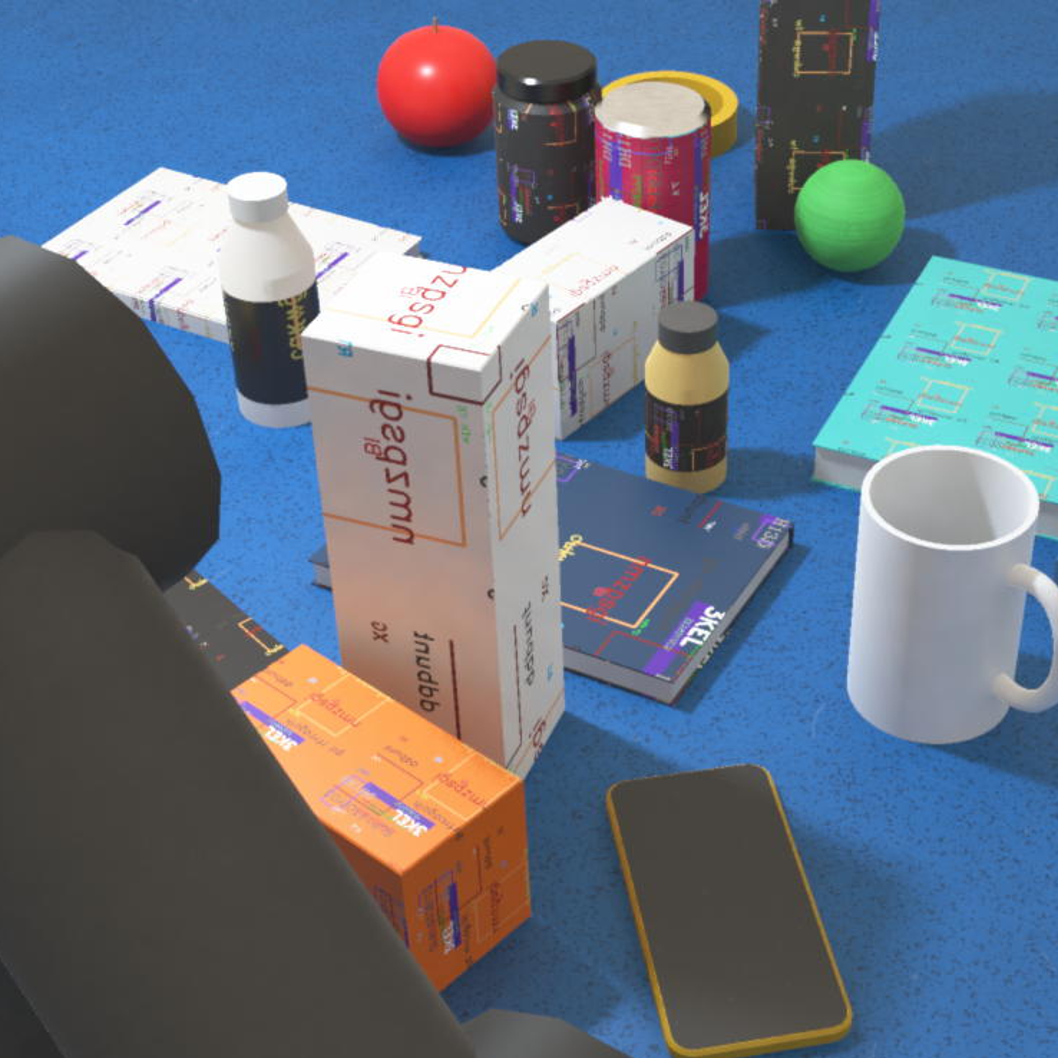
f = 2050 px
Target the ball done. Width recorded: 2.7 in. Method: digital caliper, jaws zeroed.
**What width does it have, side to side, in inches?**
2.7 in

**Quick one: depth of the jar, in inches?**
50.9 in

